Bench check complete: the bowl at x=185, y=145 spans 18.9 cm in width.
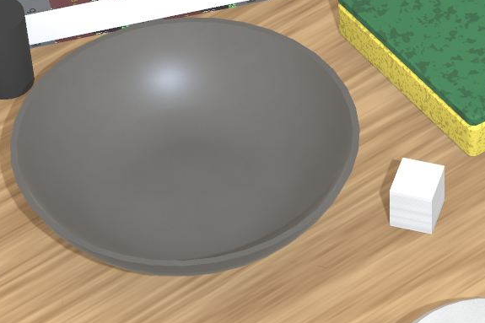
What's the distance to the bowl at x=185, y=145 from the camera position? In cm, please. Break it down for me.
True size: about 18.9 cm (given)
Edge pixels: (10, 147), (358, 147)
Size in the image = 358 - 10 = 348 px
Focal length: about 2540 px
Depth = focal length * true size / size in the image = 2540 * 18.9 / 348 = 137.9 cm
